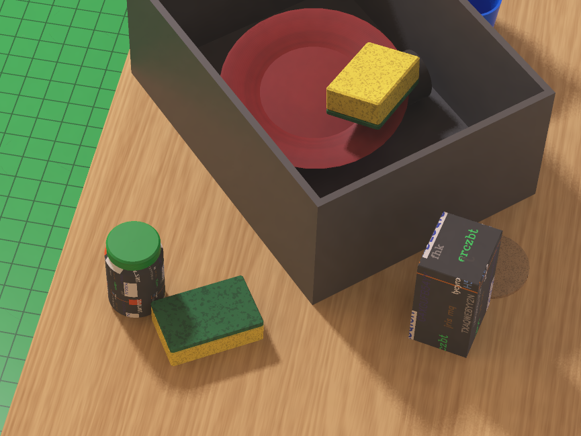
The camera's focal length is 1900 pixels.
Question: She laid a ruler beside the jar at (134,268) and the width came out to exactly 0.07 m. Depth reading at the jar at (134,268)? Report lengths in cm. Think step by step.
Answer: True span ≈ 7.0 cm, as given
Edges: (106, 270), (163, 267)
Span in the image = √((163 − 106)² + (270 − 267)²) = 57 px
Distance from the camera = focal length × true span / span in the image = 1900 × 7.0 / 57 = 233.3 cm
